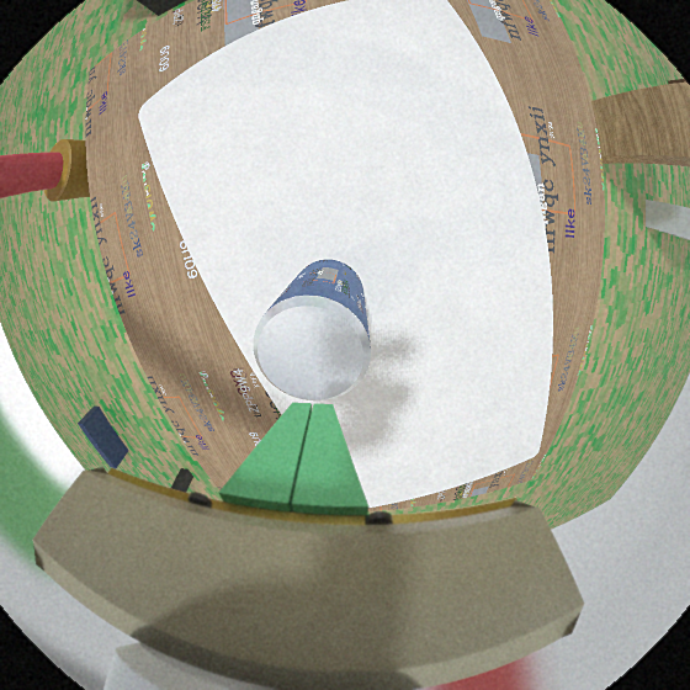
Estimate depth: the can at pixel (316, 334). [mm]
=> 136mm
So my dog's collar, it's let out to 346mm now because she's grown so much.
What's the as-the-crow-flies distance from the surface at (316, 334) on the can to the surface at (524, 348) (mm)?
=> 265mm
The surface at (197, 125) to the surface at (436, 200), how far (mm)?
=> 243mm
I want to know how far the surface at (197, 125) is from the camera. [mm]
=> 170mm
